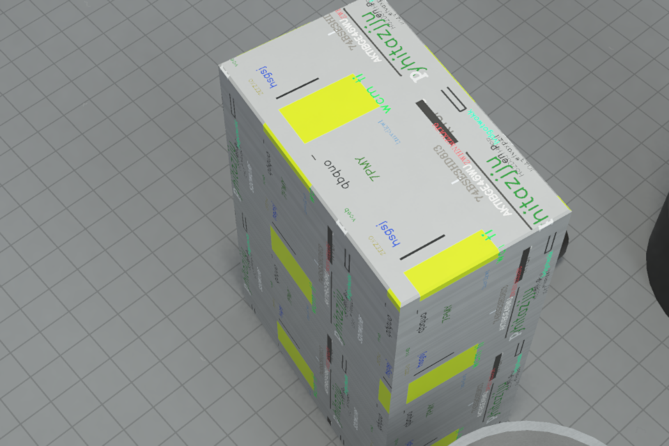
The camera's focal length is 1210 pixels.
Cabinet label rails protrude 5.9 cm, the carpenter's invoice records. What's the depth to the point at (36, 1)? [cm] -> about 60 cm
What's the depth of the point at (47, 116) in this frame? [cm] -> about 56 cm
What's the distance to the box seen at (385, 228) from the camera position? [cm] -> about 35 cm
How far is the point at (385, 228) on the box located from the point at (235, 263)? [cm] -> about 18 cm
